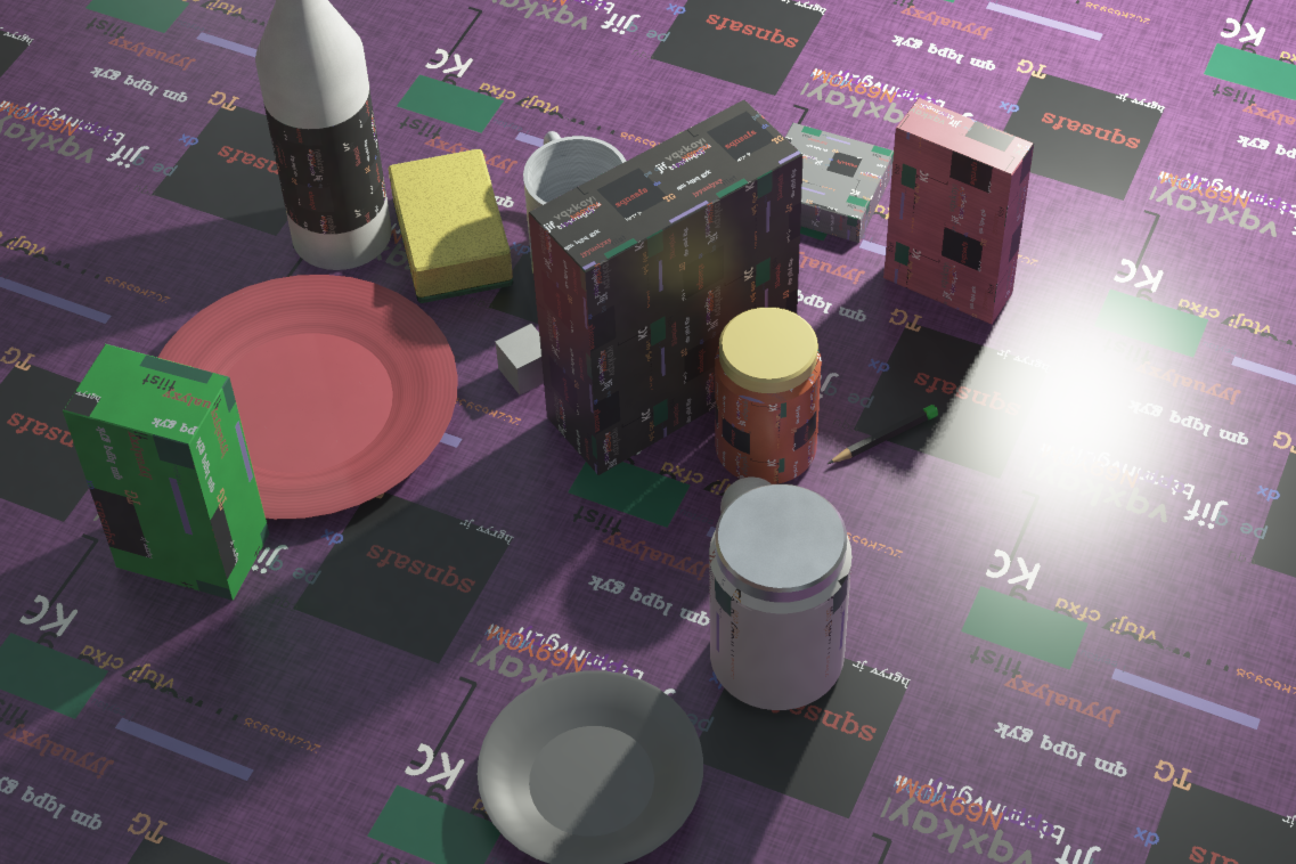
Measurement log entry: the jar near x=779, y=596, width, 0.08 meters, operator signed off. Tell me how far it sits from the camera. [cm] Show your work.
Real span ≈ 8.0 cm (given)
Edge pixels: (710, 597), (848, 597)
Apparent span = 848 - 710 = 138 px
Focal length ≈ 2390 px
Distance = focal length · real span / apparent span = 2390 · 8.0 / 138 = 138.6 cm
